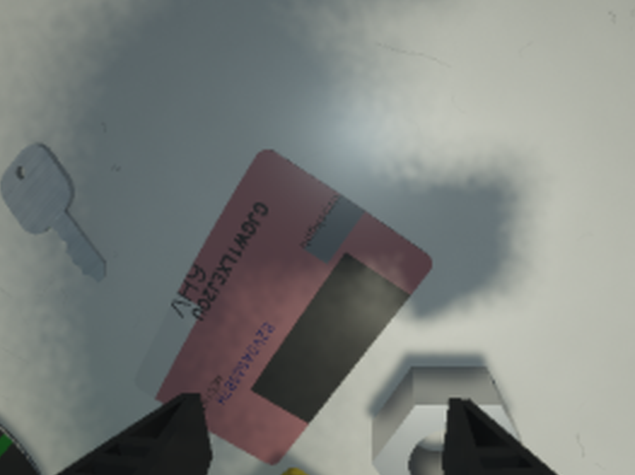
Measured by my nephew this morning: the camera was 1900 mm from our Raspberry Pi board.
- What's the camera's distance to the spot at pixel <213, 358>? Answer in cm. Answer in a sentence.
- The depth is 14.6 cm.
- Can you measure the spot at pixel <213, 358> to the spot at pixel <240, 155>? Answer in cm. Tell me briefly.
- Just about 5.9 cm.
